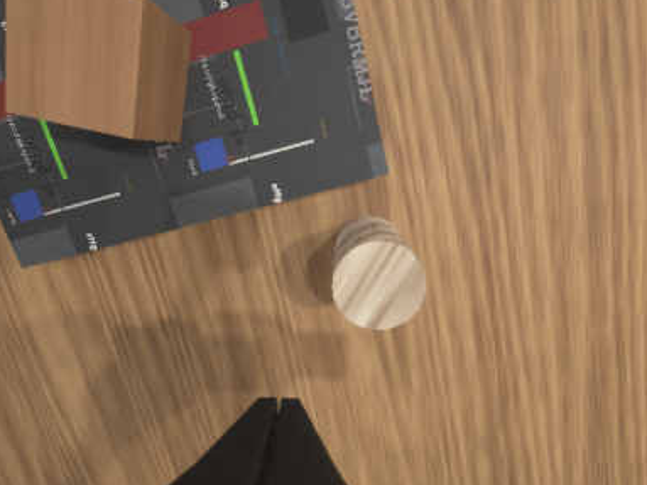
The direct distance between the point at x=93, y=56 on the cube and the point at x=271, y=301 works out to 14.3 centimeters.
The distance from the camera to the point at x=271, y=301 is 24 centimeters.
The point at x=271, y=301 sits 24 centimeters from the camera.
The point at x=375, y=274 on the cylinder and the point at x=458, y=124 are 10.1 centimeters apart.
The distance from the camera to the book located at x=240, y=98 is 18.5 centimeters.
